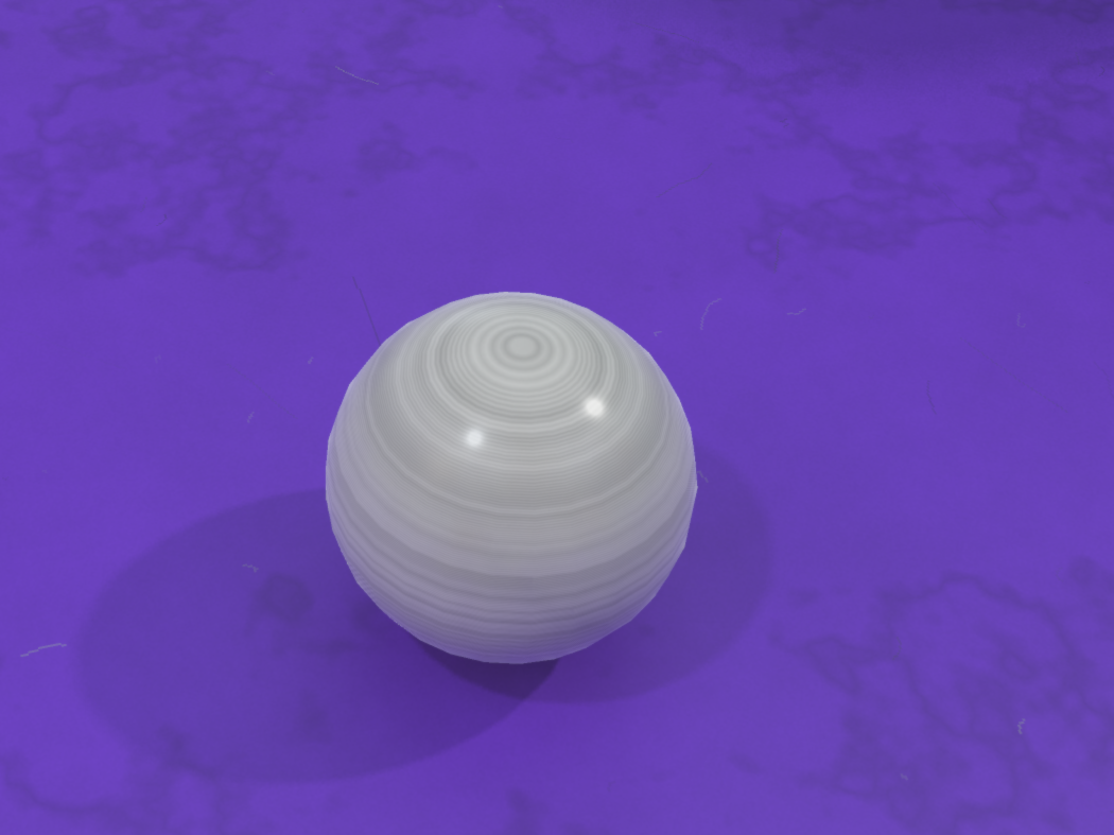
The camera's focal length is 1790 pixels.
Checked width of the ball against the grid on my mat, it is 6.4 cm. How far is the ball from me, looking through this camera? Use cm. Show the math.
Physical size = 6.4 cm (from the question)
Opposite edges: (345, 560), (676, 395)
Size in the image = sqrt((676 - 345)^2 + (560 - 395)^2) = 370 px
Depth = focal length * physical size / size in the image = 1790 * 6.4 / 370 = 31.0 cm
